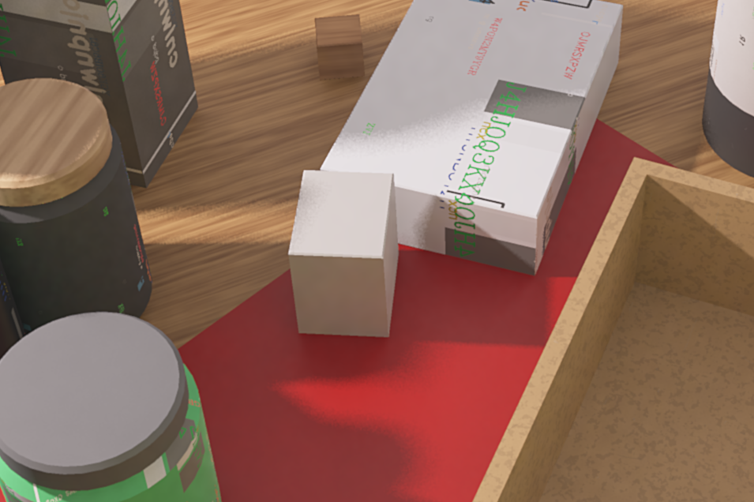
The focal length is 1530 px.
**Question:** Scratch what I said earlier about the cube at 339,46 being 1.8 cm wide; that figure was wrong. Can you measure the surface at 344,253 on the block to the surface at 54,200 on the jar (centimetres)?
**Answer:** Straight line: 12.8 cm.

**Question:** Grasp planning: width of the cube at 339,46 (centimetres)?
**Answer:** It measures about 2.4 cm.

